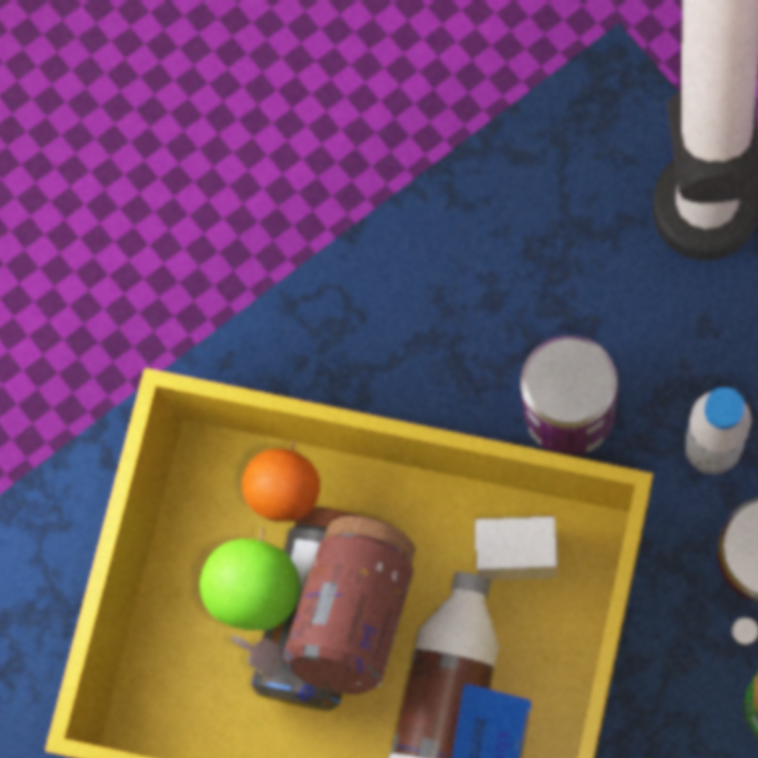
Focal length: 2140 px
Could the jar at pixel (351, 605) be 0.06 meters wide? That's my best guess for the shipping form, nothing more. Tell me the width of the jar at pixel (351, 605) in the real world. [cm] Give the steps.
Distance from the camera ~ 160.0 cm
Edge pixels: (305, 591), (398, 619)
Span in the image = sqrt((398 - 305)**2 + (619 - 591)**2) = 97 px
Physical span = distance from the camera * span in the image / focal length = 160.0 * 97 / 2140 = 7.3 cm
